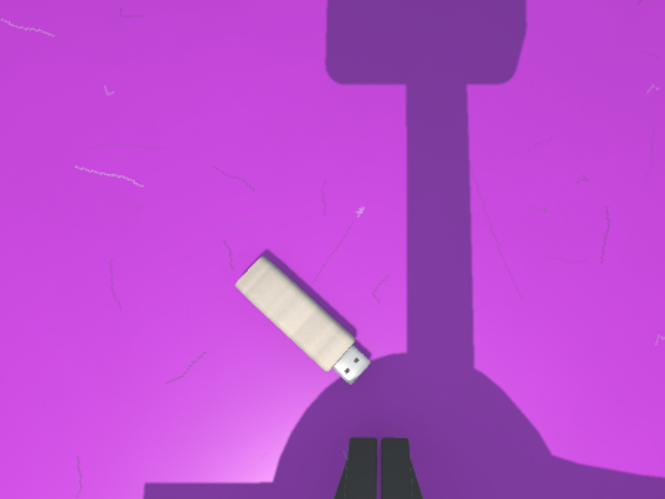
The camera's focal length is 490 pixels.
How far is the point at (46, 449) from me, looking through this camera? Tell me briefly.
About 14 cm.

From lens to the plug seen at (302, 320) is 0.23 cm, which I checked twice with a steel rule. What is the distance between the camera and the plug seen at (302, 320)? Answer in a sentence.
About 13 cm, going by the photo. Is 0.23 cm a typo?

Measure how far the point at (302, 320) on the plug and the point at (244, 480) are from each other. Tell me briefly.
The distance is about 5 cm.

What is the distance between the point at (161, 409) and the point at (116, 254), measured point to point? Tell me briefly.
It's about 5 cm.

